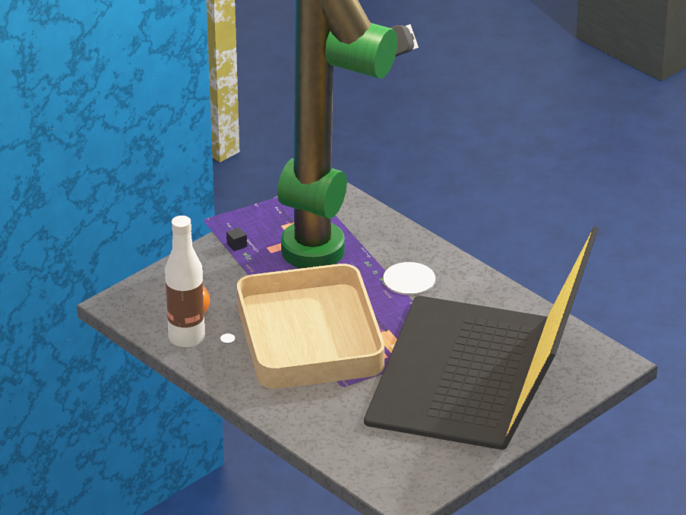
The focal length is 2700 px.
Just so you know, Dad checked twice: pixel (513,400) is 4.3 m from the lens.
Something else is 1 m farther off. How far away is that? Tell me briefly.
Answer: Going by the figure you gave, it's 5.3 m.
